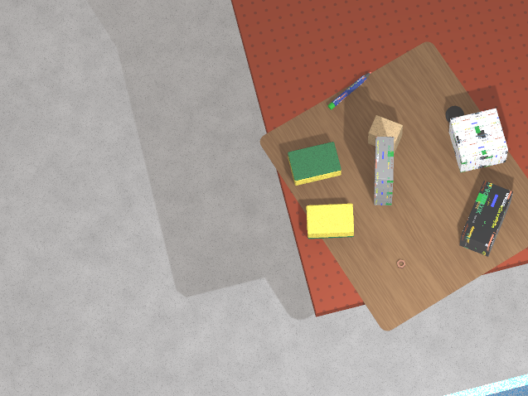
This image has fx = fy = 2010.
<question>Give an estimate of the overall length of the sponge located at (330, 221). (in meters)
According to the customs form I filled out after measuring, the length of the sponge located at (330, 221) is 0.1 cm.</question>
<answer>It looks closer to 0.1 m, so I'd double-check that 0.1 cm.</answer>
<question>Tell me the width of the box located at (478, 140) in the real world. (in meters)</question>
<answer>0.11 m</answer>
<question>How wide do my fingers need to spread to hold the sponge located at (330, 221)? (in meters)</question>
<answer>0.07 m</answer>
